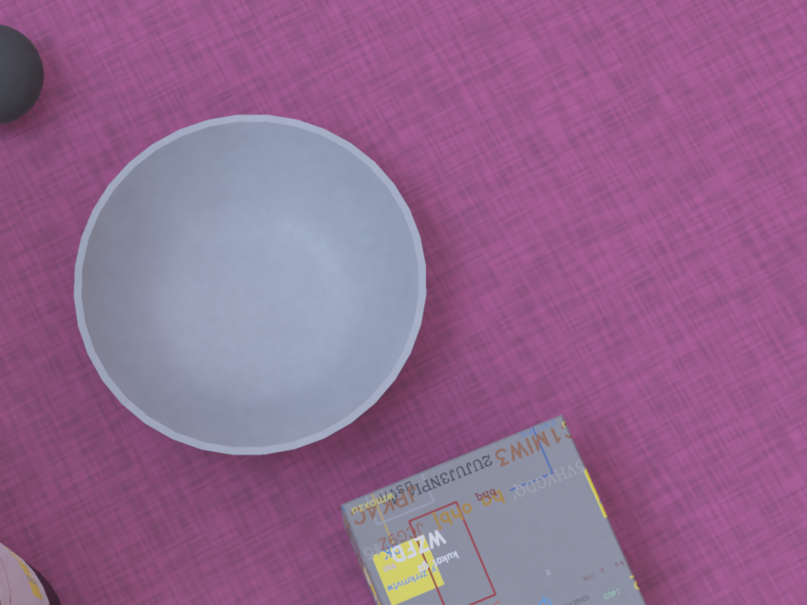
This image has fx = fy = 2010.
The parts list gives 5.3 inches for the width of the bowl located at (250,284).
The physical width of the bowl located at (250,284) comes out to 5.3 inches.
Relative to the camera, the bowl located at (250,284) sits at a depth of 31.8 inches.
